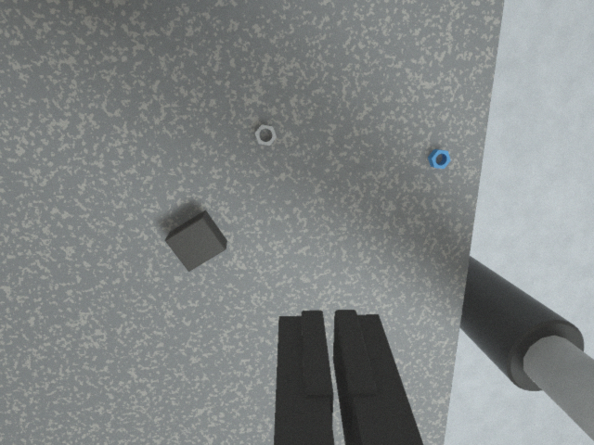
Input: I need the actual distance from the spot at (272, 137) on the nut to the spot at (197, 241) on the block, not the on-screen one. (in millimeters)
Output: I'd say 107 mm.
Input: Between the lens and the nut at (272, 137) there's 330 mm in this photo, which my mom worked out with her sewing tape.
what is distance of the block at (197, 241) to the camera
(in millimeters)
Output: The depth is 331 mm.
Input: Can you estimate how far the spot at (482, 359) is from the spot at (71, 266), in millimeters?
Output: 1346 mm
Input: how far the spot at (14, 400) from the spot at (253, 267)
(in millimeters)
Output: I get 274 mm.
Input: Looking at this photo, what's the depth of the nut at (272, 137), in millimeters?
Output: The depth is 330 mm.
